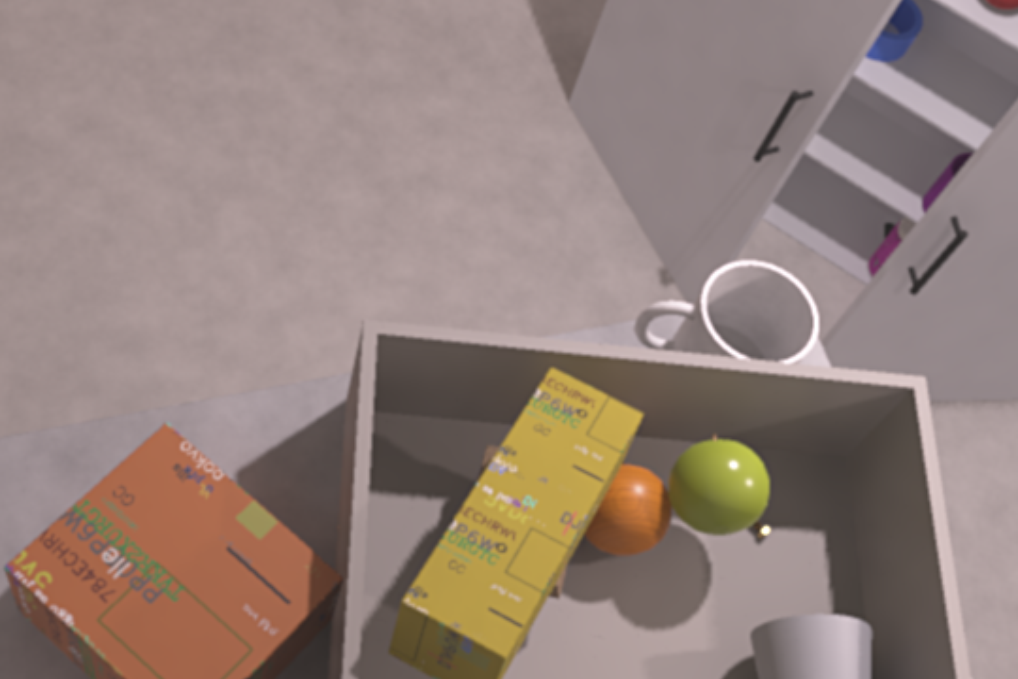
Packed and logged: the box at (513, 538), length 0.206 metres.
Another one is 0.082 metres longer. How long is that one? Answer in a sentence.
That comes to 0.288 metres.

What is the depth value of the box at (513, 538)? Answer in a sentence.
The scene depth at the box at (513, 538) is 0.811 metres.

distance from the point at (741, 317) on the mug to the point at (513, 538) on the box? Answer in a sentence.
The vector from the point at (741, 317) on the mug to the point at (513, 538) on the box has a length of 0.338 metres.

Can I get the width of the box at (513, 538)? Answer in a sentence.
The width of the box at (513, 538) is 0.067 metres.

